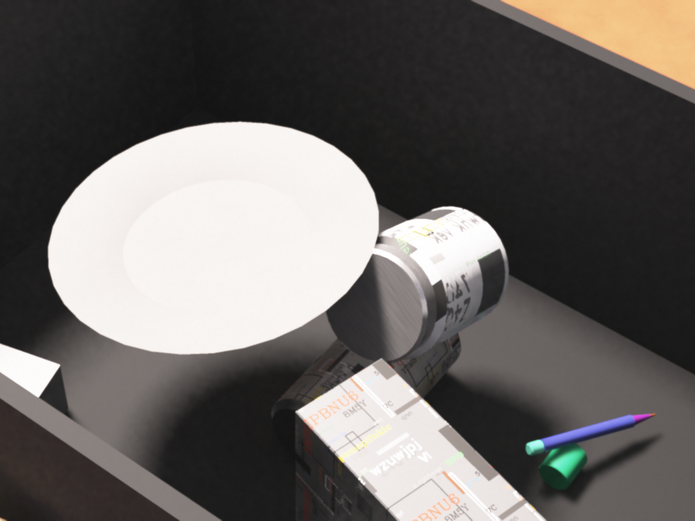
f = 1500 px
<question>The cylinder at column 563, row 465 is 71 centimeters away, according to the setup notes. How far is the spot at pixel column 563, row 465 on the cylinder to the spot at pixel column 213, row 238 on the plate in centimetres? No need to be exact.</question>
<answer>20</answer>
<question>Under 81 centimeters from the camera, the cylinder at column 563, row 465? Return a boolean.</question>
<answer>True</answer>
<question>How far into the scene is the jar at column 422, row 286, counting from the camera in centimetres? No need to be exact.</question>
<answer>64</answer>
